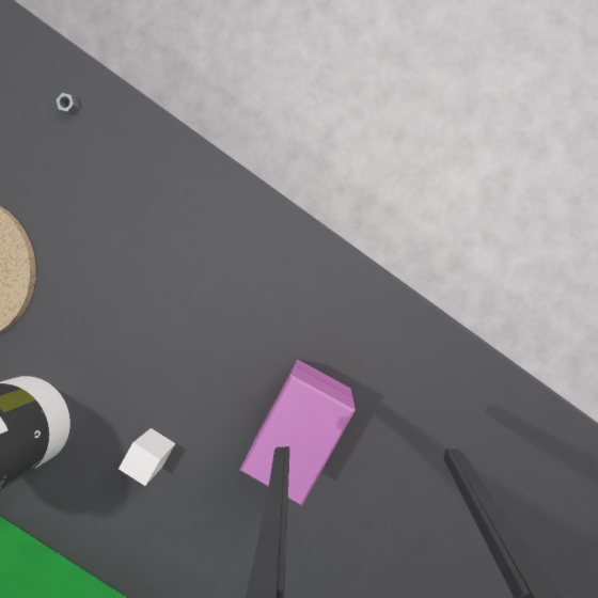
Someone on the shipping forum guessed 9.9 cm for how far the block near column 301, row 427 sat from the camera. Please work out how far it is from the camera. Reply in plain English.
I'd say 15.2 cm.
